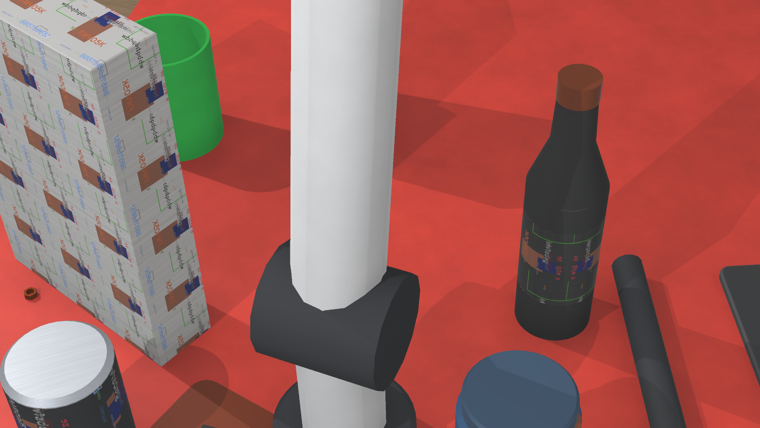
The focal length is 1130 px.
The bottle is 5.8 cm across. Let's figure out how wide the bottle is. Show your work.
Real size = 5.8 cm (given)
There's nothing to calculate: the width is 5.8 cm.
